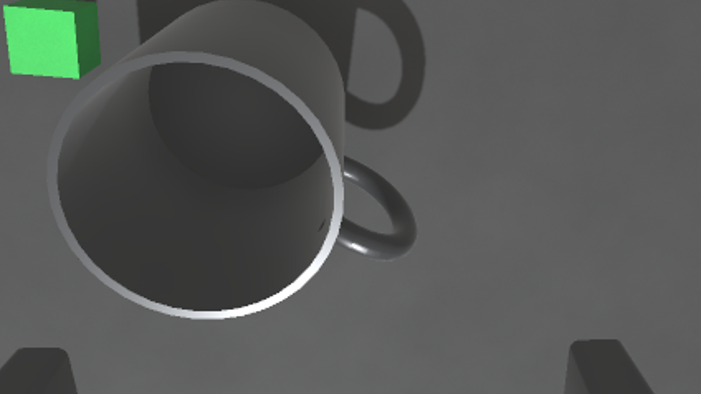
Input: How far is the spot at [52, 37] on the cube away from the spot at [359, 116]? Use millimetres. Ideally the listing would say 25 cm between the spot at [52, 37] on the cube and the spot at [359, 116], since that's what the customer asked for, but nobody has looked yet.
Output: 129 mm
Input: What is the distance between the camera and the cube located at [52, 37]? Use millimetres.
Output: 267 mm
